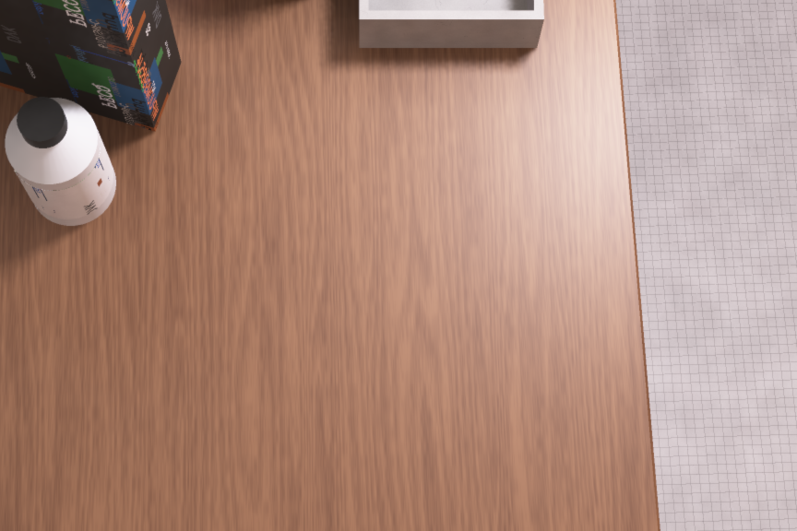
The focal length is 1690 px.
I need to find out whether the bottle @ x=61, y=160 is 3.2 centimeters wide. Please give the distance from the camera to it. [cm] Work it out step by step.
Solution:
Real size ≈ 5.8 cm
Opposite edges: (21, 182), (99, 137)
Size in the image = √((99 − 21)² + (182 − 137)²) = 90 px
Distance = focal length × real size ÷ size in the image = 1690 × 5.8 ÷ 90 = 108.9 cm
